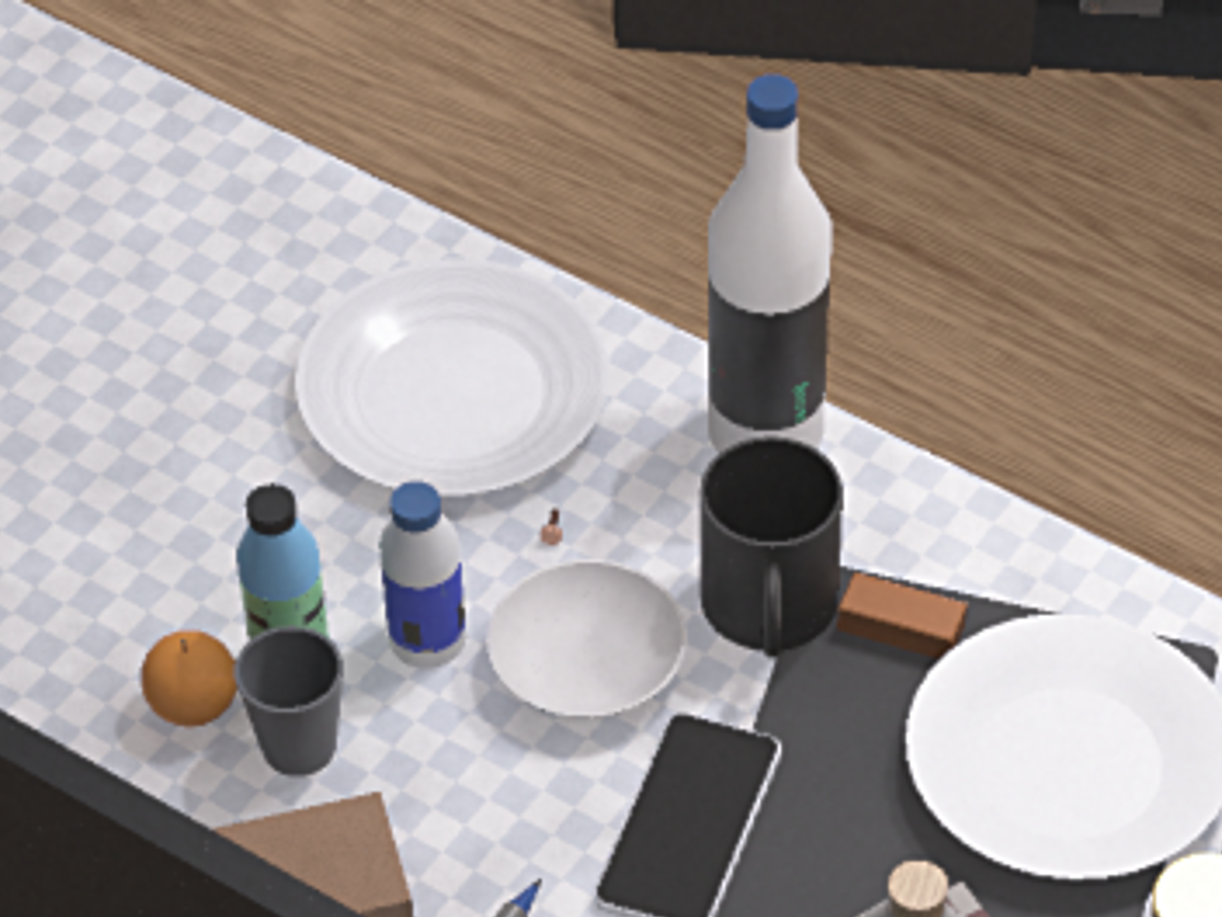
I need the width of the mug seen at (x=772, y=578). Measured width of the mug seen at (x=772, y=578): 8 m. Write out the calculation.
8 m can't be right, so I'll go by the picture.
Distance ≈ 250.3 cm
Endpoints: (702, 548), (838, 548)
Span in the image = 838 − 702 = 136 px
Focal length ≈ 4090 px
Physical span = distance × span in the image ÷ focal length = 250.3 × 136 ÷ 4090 = 8.3 cm
